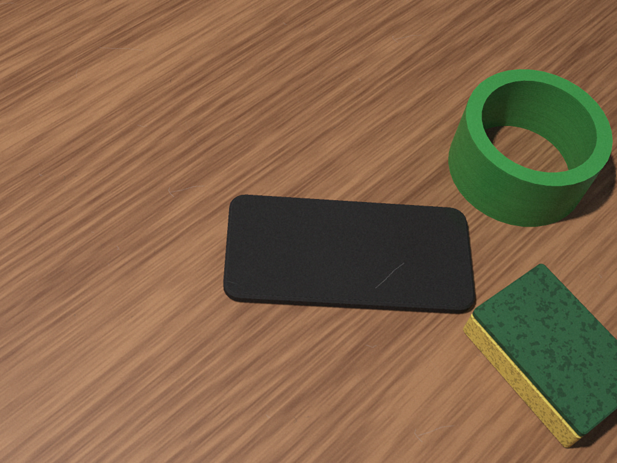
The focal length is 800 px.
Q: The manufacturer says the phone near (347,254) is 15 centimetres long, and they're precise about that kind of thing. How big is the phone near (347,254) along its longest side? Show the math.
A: Physical size = 15.0 cm (from the question)
No estimate is needed, so the answer is 15.0 cm.
